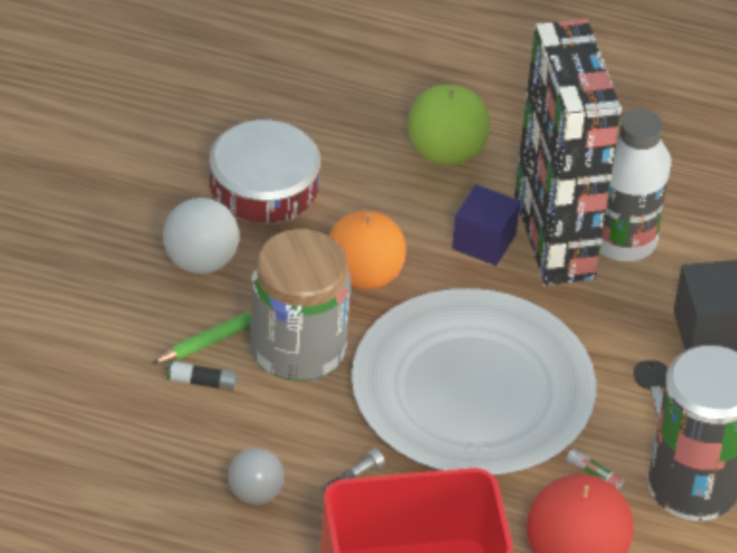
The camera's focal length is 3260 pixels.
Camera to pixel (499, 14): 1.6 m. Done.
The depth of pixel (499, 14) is 1.6 m.
